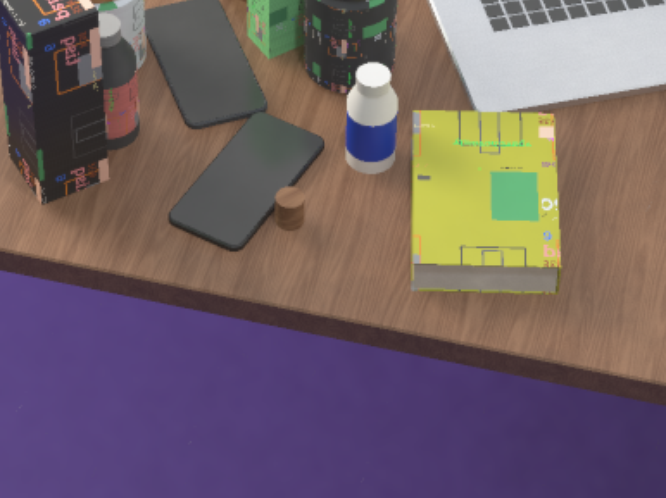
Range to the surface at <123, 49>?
Roughly 238cm.

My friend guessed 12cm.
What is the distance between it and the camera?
Roughly 238cm.

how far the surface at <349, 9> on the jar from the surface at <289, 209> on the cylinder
Roughly 19cm.

